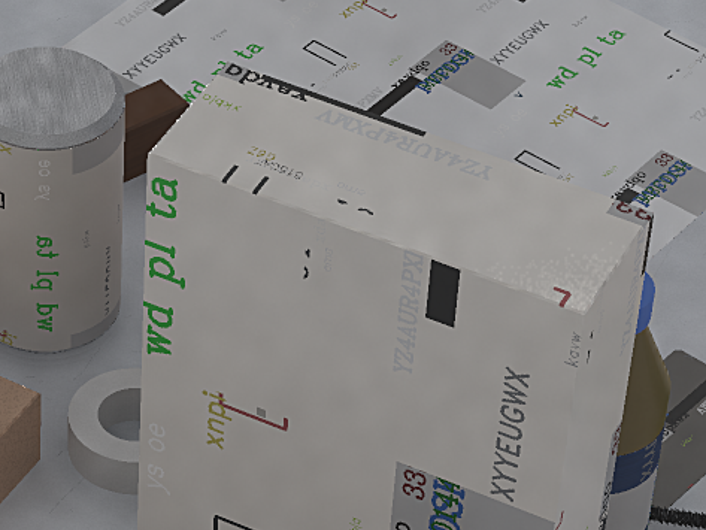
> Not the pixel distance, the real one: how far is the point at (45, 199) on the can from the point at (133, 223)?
Around 0.13 metres, point to point.
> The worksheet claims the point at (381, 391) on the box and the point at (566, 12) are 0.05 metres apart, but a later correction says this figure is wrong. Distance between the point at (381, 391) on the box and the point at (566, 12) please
The distance is about 0.47 metres.
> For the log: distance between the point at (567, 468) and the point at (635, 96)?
Roughly 0.43 metres in a straight line.
